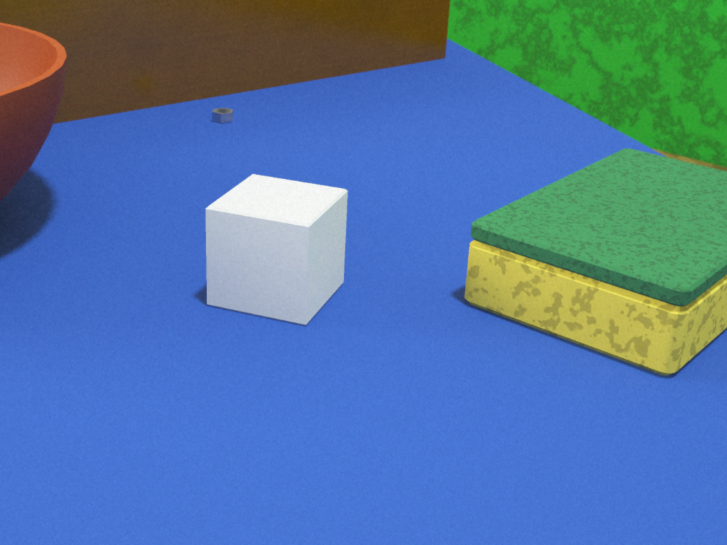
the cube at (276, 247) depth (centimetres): 31.8
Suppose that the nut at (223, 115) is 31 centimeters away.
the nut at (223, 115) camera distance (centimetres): 31
